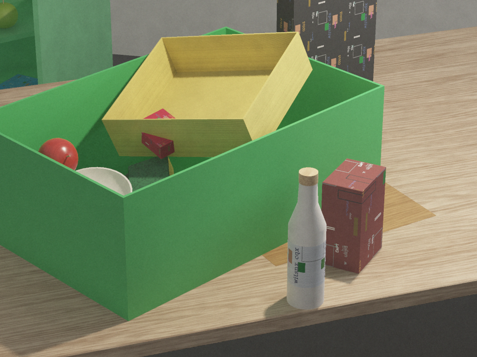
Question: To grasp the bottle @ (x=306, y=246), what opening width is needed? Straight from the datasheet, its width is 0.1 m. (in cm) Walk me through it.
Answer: Real size ≈ 10.0 cm (your figure)
Answer: 10.0 cm
